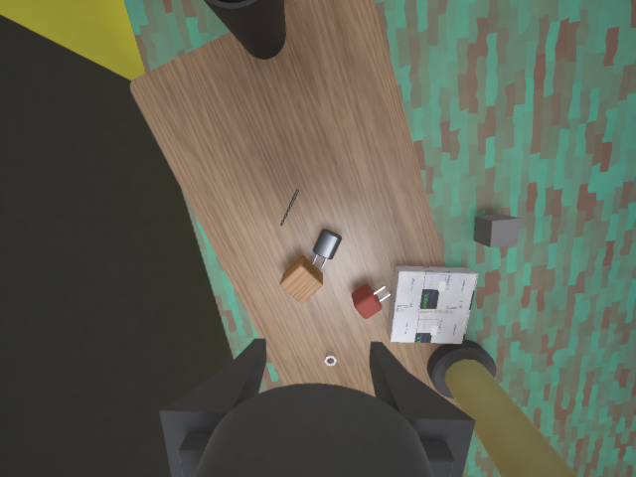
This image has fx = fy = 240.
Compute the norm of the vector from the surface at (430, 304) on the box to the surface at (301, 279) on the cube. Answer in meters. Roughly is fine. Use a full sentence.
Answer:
The Euclidean distance from the surface at (430, 304) on the box to the surface at (301, 279) on the cube measures 0.17 m.
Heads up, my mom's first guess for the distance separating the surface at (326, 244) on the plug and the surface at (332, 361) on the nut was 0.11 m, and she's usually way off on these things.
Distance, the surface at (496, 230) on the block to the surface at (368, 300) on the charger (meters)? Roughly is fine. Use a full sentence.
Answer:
The segment joining the surface at (496, 230) on the block and the surface at (368, 300) on the charger has a length of 0.17 m.
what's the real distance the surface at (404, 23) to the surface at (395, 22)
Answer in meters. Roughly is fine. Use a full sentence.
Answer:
The Euclidean distance from the surface at (404, 23) to the surface at (395, 22) measures 0.01 m.
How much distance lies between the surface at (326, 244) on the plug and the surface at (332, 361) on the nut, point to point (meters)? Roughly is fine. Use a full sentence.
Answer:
In the real scene, the surface at (326, 244) on the plug and the surface at (332, 361) on the nut are separated by 0.18 m, point to point.
